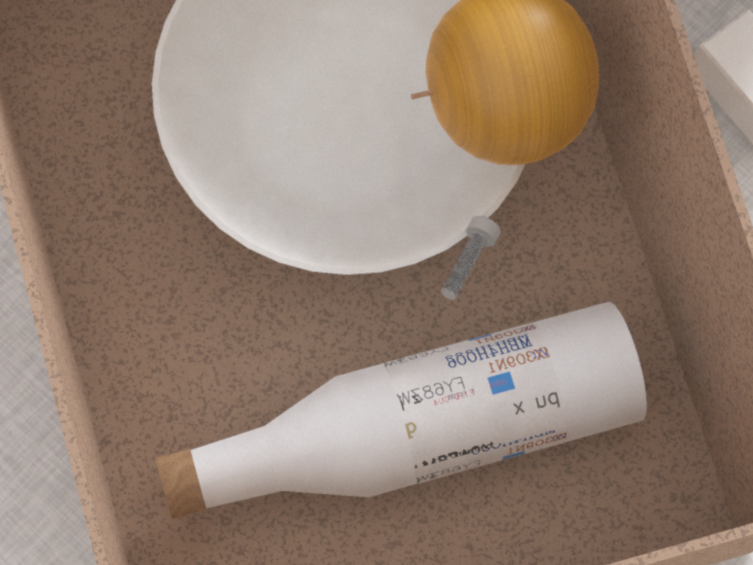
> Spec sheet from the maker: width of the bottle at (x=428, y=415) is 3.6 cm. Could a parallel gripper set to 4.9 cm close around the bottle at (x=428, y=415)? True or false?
True.
